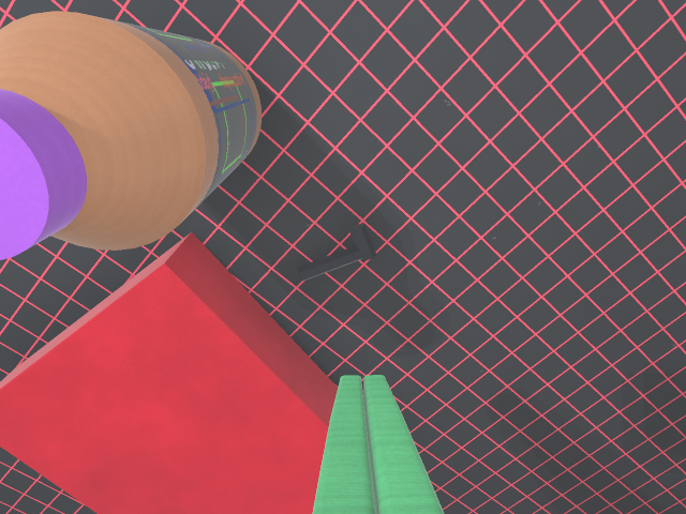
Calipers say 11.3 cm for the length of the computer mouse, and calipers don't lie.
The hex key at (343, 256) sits 23 cm from the camera.
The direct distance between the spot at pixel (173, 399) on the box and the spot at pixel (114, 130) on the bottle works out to 16.7 cm.
